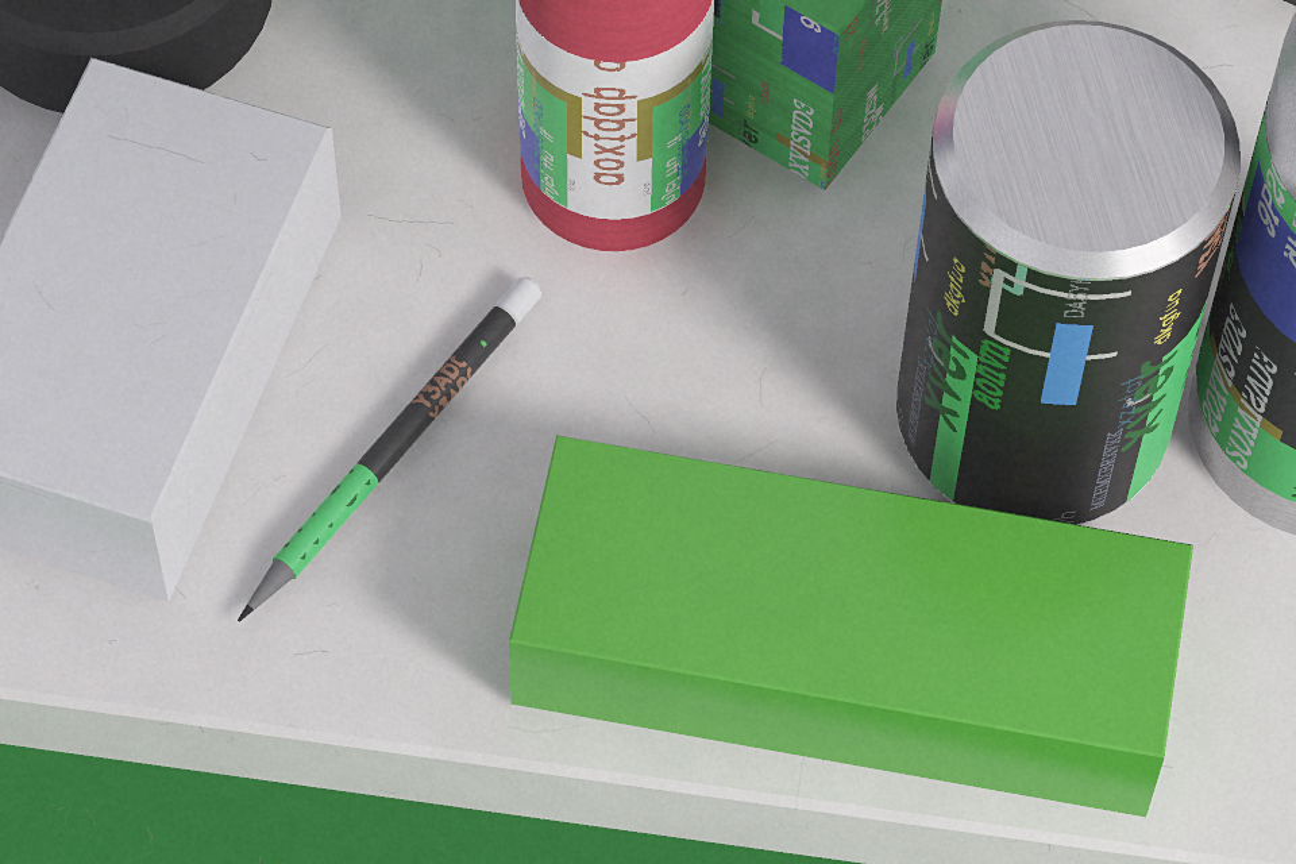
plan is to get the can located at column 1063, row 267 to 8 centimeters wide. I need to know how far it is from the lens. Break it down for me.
Real size ≈ 6.4 cm
Opposite edges: (917, 243), (1207, 293)
Size in the image = √((1207 - 917)² + (293 - 243)²) = 294 px
Focal length ≈ 3910 px
Depth = focal length · real size / size in the image = 3910 · 6.4 / 294 = 85.1 cm
